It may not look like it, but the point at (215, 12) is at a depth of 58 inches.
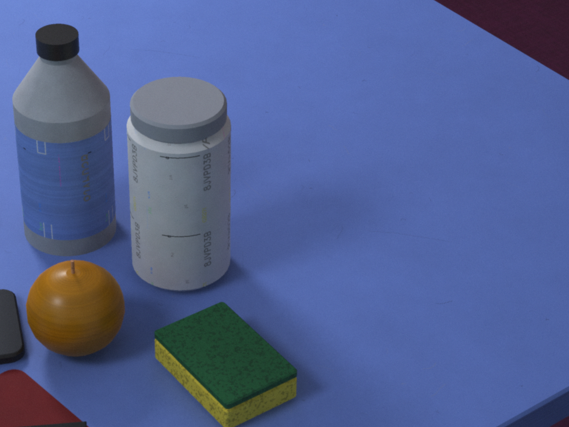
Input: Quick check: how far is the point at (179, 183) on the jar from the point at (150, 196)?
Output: 1 inch
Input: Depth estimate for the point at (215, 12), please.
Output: The answer is 58 inches.
